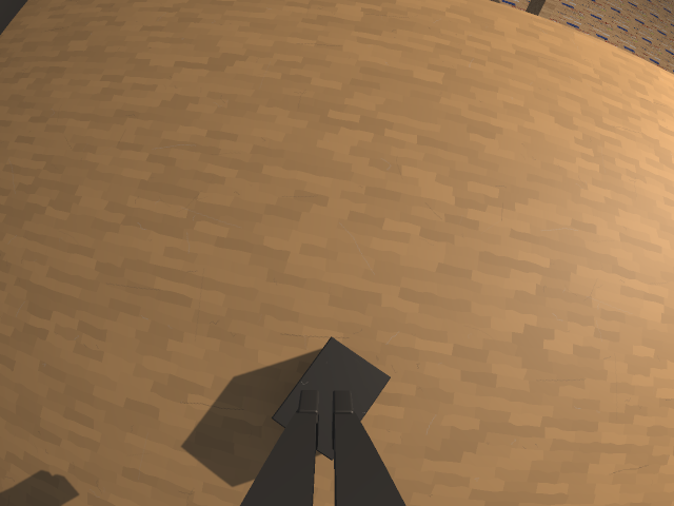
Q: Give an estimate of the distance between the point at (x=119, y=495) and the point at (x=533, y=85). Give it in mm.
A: 540 mm.
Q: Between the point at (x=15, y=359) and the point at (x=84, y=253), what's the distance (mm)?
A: 115 mm.
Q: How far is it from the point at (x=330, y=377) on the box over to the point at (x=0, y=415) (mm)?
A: 290 mm.
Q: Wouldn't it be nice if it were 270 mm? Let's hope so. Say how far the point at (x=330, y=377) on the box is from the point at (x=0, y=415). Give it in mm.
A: 290 mm.
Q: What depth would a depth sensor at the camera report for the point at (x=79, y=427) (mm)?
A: 273 mm.
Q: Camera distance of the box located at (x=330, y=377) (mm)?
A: 250 mm.
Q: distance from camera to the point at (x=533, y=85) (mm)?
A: 403 mm.
